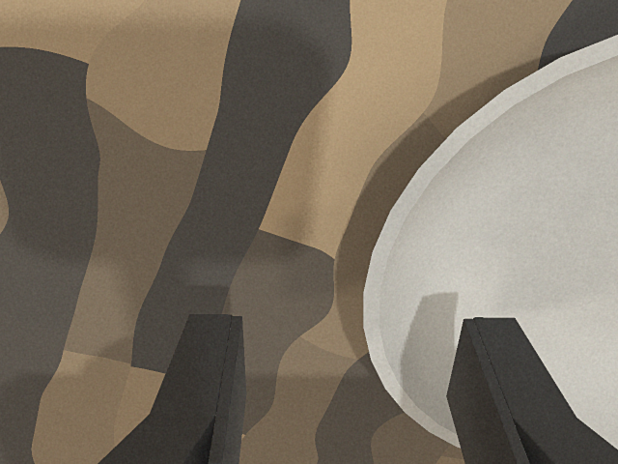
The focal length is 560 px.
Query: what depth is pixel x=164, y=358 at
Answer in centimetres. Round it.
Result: Depth: 13 cm.
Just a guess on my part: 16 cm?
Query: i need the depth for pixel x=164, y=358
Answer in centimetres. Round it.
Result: Roughly 13 cm from the viewpoint.
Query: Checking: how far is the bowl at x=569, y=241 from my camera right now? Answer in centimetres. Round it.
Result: 11 cm from the camera.
